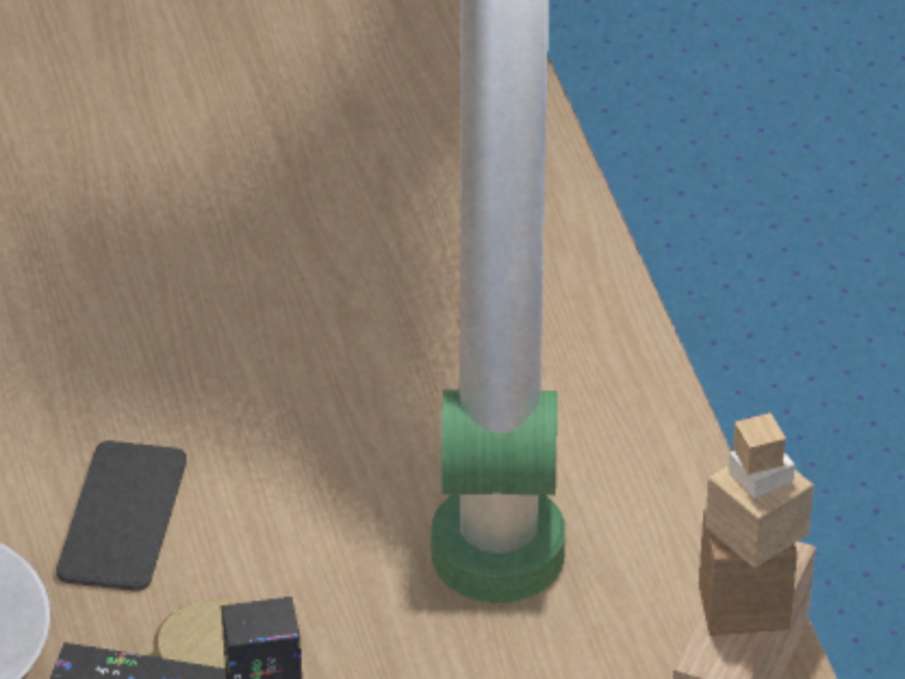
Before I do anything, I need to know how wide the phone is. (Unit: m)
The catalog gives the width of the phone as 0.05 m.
0.05 m.
